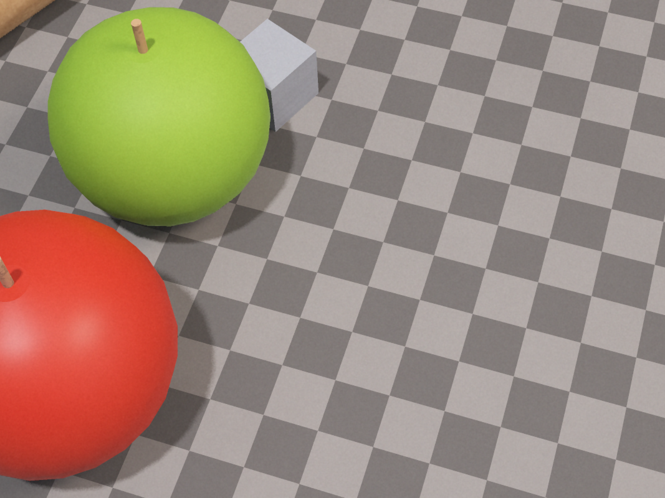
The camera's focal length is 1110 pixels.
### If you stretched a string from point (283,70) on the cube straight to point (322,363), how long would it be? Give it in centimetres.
8.8 centimeters

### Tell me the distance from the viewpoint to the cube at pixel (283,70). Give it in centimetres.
32.4 centimeters

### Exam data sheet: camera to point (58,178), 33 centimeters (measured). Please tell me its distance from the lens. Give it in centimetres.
33 centimeters

